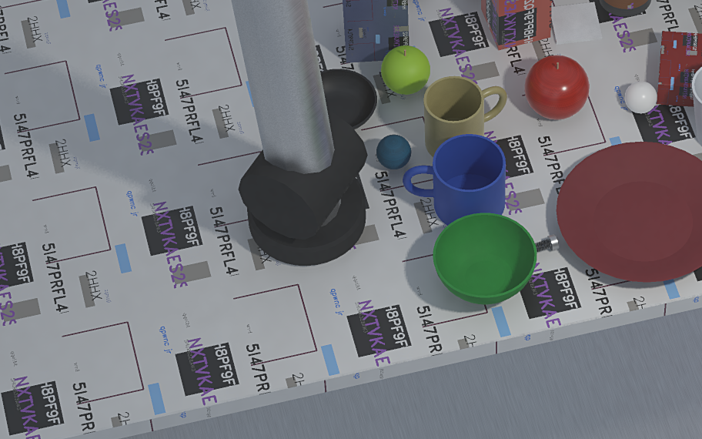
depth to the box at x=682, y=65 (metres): 3.48
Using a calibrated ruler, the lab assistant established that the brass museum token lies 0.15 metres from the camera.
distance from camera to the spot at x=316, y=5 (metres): 3.61
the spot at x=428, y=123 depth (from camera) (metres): 3.42
